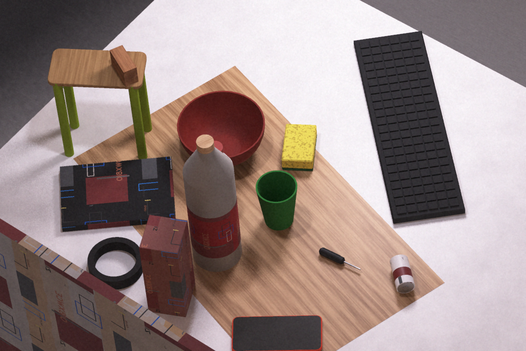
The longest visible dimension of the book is 0.2 m.
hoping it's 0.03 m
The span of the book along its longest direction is 0.2 m.
